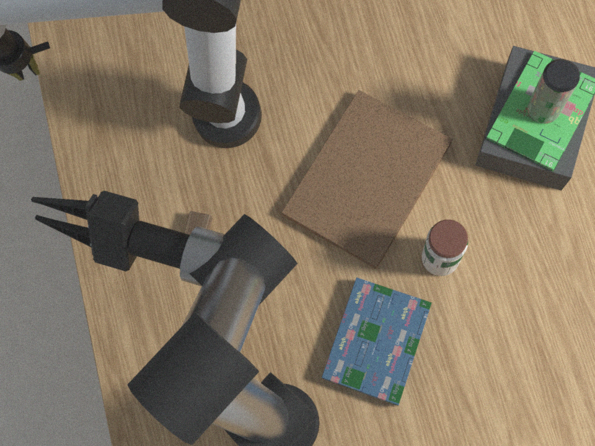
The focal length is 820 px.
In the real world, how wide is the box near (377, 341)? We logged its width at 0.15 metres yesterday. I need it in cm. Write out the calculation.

Real size ≈ 15.0 cm (as stated)
There's nothing to calculate: the width is 15.0 cm.
